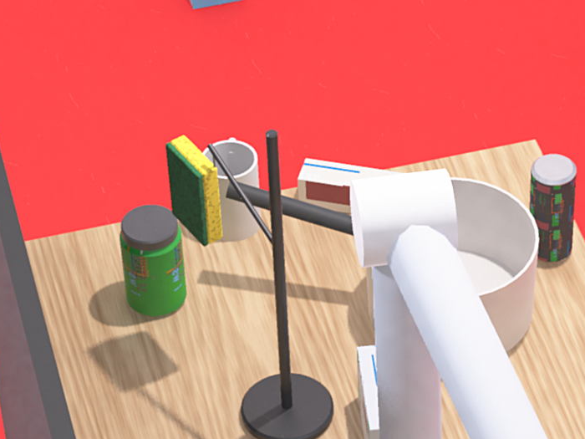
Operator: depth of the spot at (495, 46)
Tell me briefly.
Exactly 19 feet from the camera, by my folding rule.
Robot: Depth: 19 feet.
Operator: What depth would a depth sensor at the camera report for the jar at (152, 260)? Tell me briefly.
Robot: That's 13 feet.
